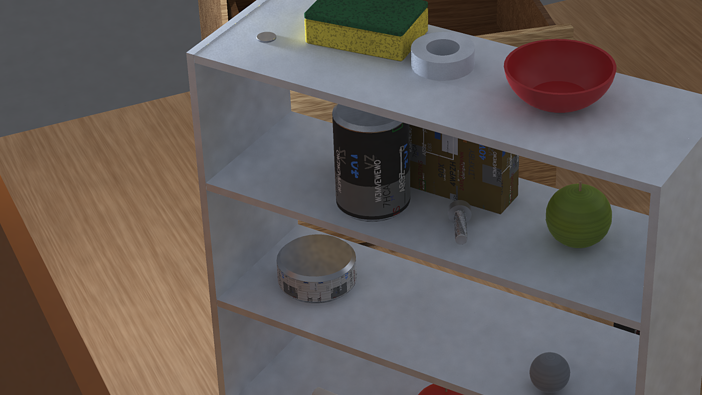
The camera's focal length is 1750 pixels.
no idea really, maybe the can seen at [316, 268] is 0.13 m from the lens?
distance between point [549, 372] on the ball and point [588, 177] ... 0.67 m.
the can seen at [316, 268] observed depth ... 1.85 m.
